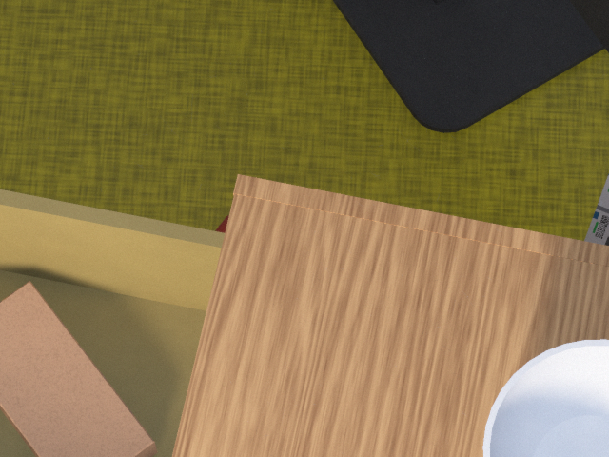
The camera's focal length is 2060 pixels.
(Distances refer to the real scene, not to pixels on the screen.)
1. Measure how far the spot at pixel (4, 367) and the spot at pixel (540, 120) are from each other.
16.9 inches
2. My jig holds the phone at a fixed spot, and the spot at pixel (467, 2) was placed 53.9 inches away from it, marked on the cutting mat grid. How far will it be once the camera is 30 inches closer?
23.9 inches
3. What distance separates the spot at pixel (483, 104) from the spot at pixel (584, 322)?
15.2 inches
